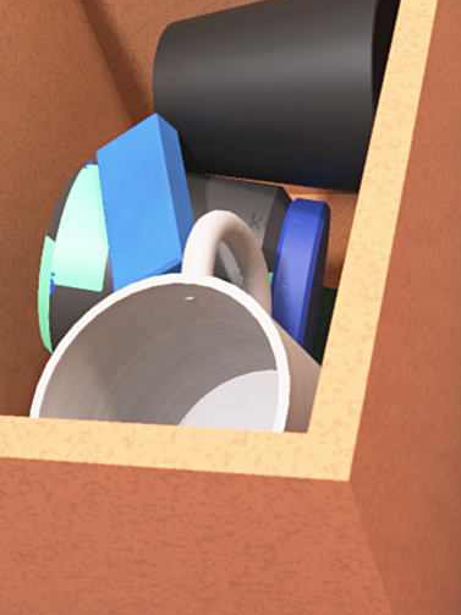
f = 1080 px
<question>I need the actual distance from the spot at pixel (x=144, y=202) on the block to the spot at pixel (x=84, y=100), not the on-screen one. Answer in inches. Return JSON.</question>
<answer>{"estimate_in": 6}</answer>
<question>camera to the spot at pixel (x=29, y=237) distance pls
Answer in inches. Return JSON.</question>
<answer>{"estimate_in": 18.4}</answer>
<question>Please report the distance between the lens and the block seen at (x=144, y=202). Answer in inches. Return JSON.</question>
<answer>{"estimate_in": 14.9}</answer>
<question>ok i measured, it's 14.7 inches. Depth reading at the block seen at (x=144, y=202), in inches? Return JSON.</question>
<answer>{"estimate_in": 14.7}</answer>
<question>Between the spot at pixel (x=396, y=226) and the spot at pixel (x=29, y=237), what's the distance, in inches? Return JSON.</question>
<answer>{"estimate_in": 9.8}</answer>
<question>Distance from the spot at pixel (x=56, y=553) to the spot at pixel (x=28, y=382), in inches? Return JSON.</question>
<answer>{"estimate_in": 8}</answer>
